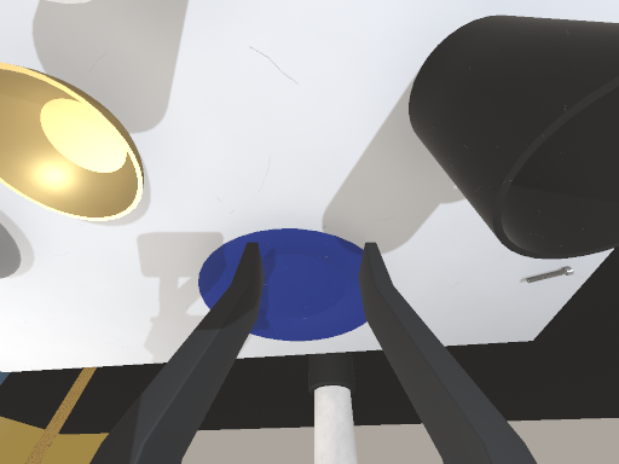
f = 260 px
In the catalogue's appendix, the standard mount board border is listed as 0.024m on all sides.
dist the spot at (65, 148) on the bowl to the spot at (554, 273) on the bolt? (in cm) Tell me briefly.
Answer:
46.5 centimeters or so.
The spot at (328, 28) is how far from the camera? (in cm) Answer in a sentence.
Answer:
The depth is 14.8 centimeters.
